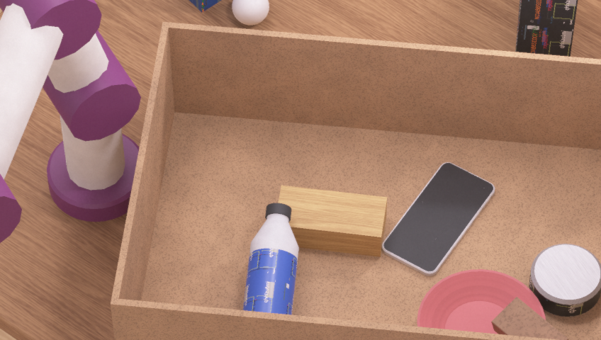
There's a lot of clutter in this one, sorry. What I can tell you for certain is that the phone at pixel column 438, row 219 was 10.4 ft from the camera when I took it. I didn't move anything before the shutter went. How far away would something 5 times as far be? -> 52 ft
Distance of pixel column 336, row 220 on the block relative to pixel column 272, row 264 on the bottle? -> roughly 0.4 ft
